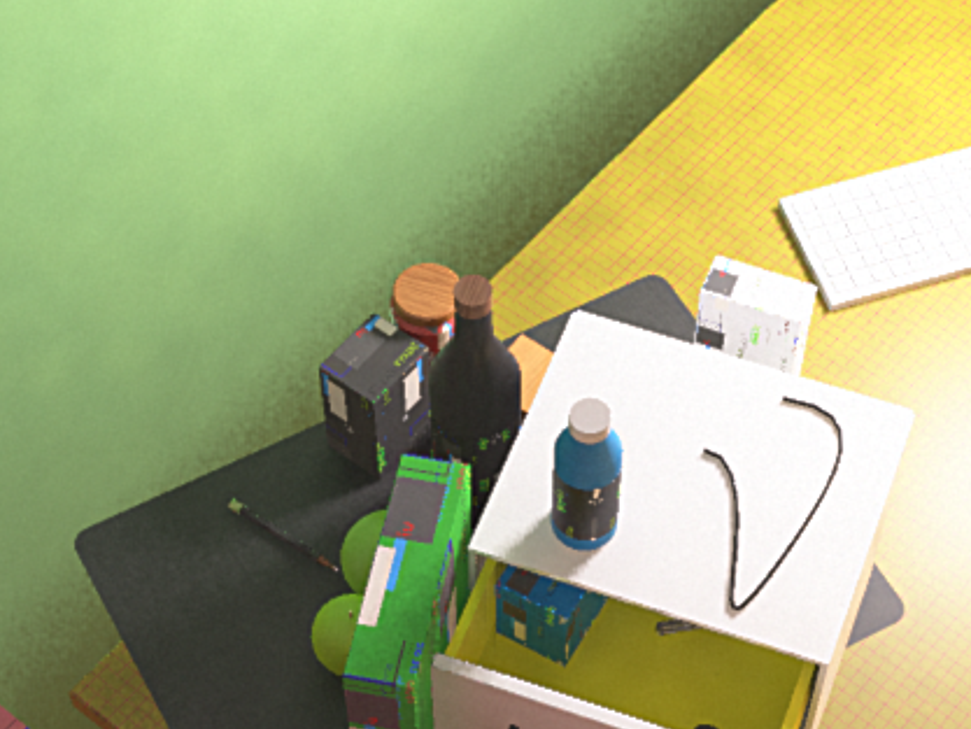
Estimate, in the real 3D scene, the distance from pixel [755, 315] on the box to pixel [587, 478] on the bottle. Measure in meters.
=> Approx. 0.38 m.
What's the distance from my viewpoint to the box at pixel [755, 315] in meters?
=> Approx. 1.91 m.
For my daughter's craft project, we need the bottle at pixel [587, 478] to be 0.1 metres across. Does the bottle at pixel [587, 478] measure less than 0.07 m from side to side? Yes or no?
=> Yes.
